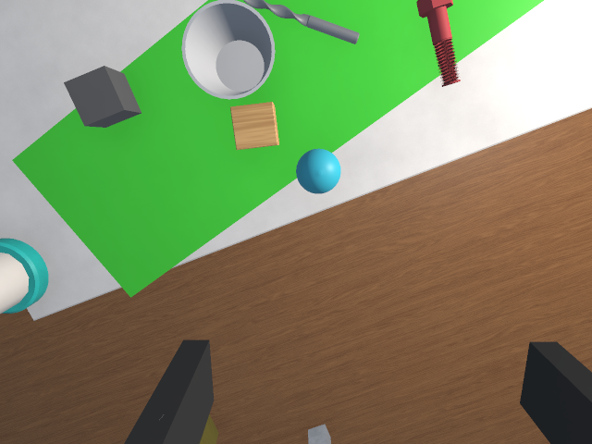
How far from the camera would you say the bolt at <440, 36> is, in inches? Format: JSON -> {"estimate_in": 15}
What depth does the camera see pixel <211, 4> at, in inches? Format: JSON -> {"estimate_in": 13}
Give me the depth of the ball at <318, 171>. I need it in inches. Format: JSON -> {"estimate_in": 15}
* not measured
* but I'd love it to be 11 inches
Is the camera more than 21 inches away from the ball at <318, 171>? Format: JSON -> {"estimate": false}
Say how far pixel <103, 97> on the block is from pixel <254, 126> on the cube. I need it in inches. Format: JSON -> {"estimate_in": 6}
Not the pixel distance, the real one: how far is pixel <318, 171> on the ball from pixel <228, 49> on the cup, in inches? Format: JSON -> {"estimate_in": 7}
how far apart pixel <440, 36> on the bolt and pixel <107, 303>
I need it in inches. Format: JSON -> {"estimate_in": 58}
